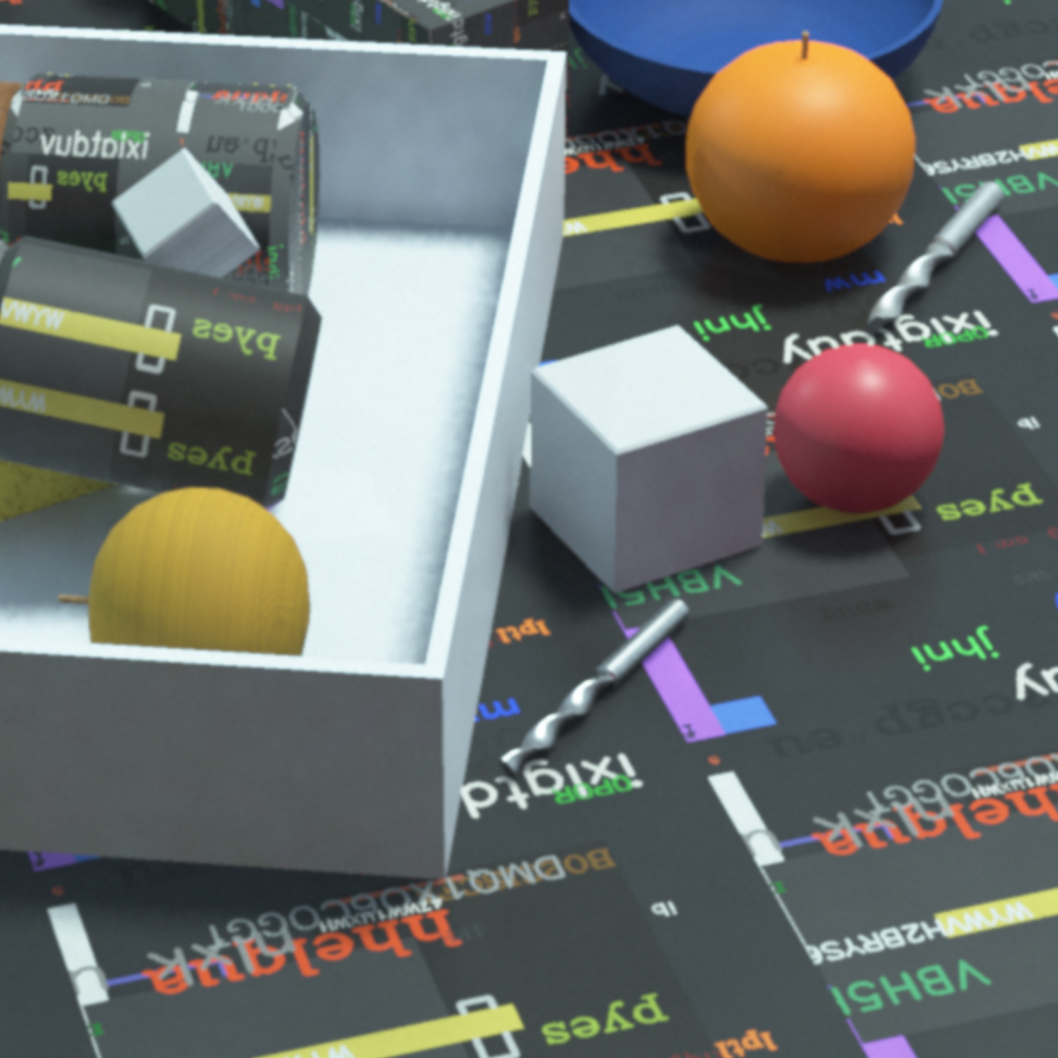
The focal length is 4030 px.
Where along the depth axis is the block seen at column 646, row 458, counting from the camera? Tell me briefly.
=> Approximately 4.3 ft.
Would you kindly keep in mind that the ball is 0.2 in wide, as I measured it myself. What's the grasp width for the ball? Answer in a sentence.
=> That 0.2 in doesn't fit this picture. I'd estimate 0.2 ft.
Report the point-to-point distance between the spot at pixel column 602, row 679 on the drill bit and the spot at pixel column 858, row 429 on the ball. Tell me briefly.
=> Just about 0.4 ft.
